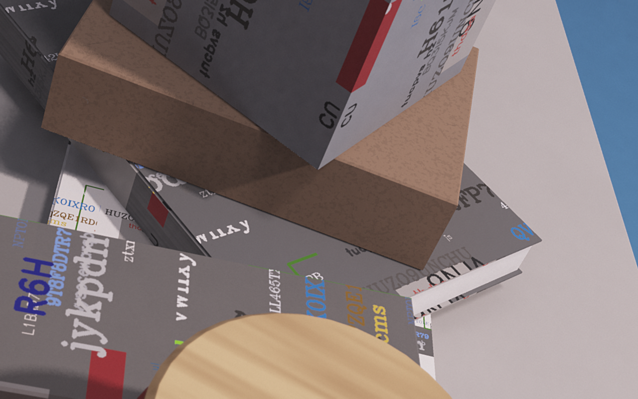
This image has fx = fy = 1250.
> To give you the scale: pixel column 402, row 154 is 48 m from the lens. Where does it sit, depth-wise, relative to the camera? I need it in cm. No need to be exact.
It looks closer to 48 cm, so I'd double-check that 48 m.
